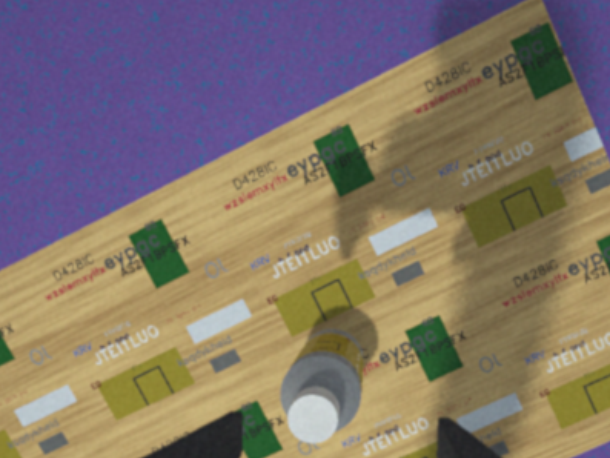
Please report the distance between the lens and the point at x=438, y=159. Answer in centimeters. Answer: 31.6 cm
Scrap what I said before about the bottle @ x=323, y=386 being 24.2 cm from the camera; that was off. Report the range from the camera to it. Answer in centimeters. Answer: 23 cm
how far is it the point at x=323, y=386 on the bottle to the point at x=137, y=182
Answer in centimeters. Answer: 24.4 cm
